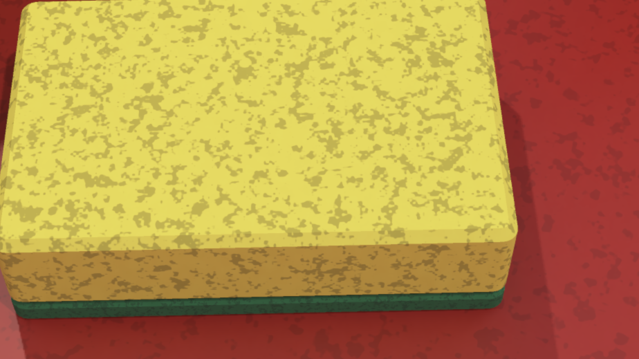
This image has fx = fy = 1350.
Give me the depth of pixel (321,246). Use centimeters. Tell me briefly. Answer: Approximately 27.3 centimeters.
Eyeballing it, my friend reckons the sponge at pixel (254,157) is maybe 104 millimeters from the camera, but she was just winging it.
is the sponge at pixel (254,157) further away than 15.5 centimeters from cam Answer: yes
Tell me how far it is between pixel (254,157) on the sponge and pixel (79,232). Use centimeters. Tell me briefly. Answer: 4 centimeters or so.
